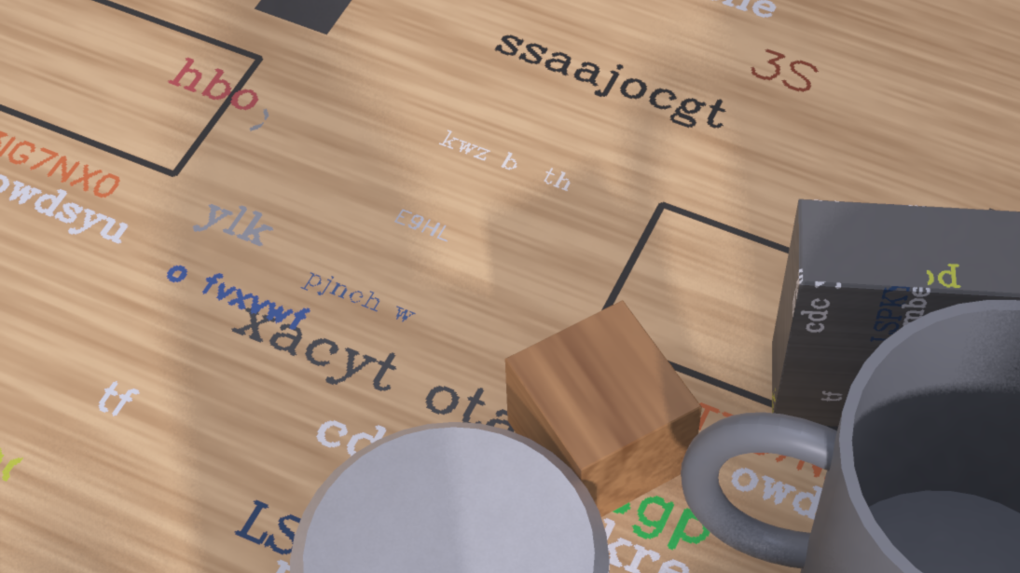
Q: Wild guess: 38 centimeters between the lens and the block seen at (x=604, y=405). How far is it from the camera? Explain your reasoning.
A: Actual size ≈ 4.2 cm
Edge pixels: (548, 449), (667, 361)
Apparent size = √((667 - 548)² + (449 - 361)²) = 148 px
Focal length ≈ 1790 px
Depth = focal length × actual size / apparent size = 1790 × 4.2 / 148 = 50.8 cm
